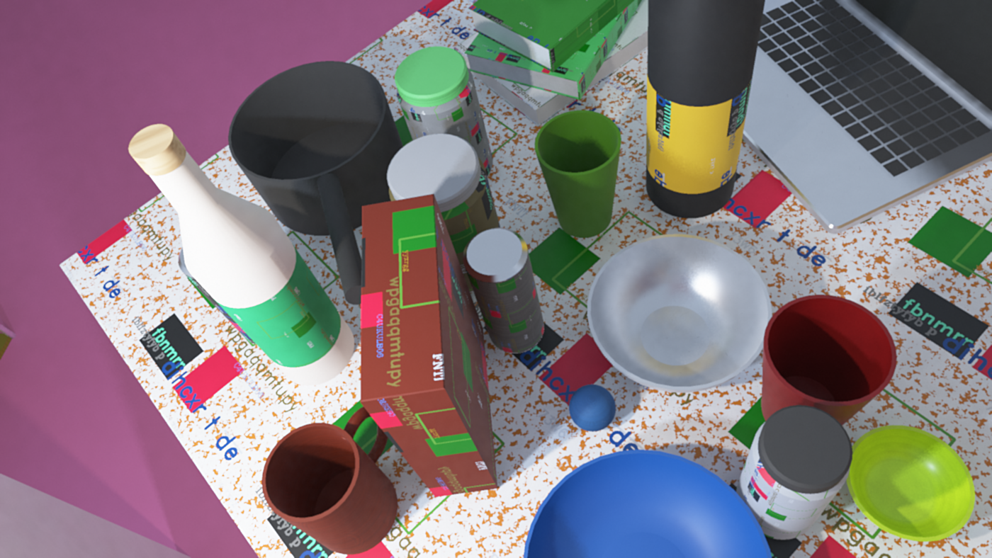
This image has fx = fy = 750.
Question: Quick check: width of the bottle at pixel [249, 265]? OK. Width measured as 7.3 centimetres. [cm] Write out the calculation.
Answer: Physical size = 7.3 cm (given)
There's nothing to calculate: the width is 7.3 cm.
